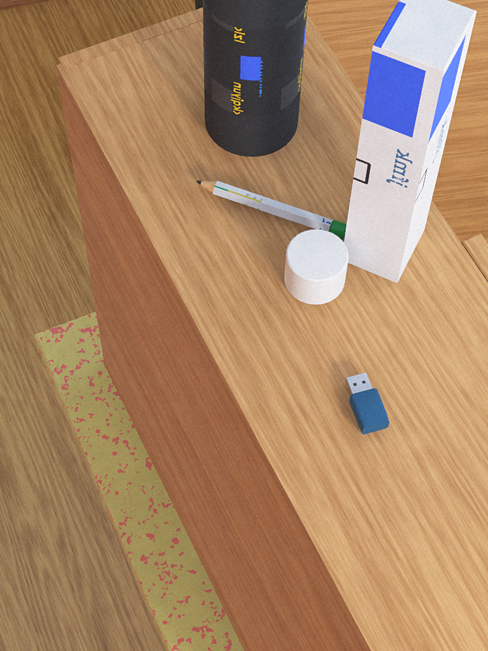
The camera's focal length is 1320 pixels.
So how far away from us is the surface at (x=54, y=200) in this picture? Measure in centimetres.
246.1
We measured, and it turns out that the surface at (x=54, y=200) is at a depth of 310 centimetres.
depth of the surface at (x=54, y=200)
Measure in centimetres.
310
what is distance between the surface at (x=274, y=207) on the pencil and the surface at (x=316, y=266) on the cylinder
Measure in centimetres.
7.7
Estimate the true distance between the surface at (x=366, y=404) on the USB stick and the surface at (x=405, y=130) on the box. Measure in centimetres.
19.9
